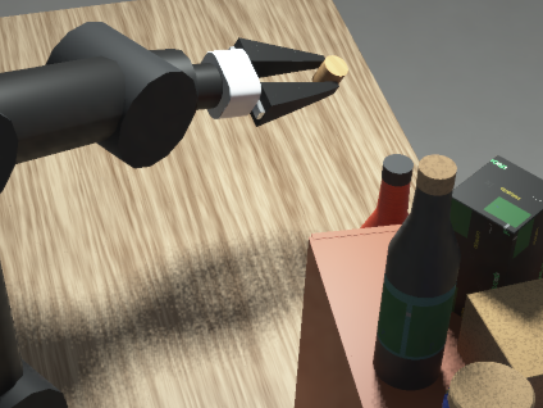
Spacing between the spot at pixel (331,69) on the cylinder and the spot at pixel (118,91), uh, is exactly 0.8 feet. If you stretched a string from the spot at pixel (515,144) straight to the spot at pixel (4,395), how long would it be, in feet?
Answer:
5.4 feet
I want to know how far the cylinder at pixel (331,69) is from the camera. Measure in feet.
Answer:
4.4 feet
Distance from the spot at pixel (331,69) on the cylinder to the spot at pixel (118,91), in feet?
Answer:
0.8 feet
